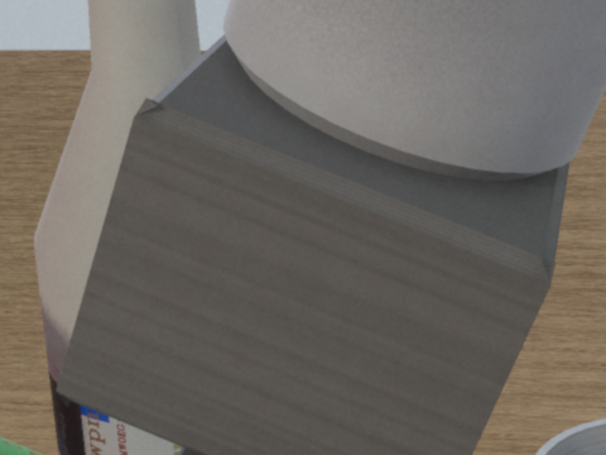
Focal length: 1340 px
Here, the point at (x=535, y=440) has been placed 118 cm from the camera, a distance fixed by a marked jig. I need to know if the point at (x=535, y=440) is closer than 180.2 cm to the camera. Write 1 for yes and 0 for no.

1

